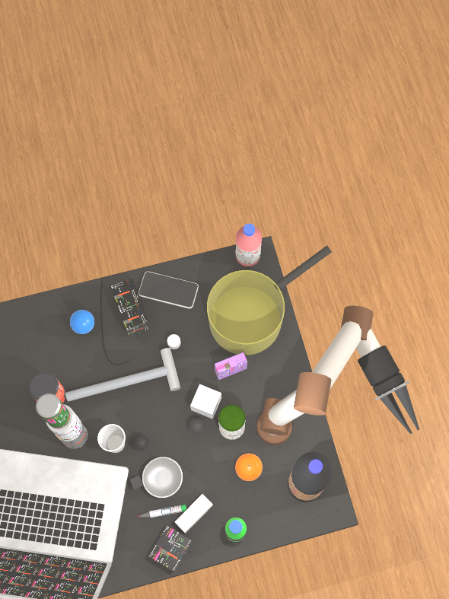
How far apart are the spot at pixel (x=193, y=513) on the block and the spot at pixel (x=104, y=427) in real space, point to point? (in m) 0.3 m
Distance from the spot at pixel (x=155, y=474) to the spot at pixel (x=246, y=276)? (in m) 0.56 m
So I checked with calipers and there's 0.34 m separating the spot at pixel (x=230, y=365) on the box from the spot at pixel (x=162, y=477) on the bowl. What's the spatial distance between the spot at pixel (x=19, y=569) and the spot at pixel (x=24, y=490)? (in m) 0.22 m
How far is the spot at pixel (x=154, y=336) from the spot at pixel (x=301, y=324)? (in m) 1.02 m
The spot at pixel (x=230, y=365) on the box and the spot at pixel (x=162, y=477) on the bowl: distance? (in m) 0.34 m
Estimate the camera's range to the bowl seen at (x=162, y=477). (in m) 2.37 m
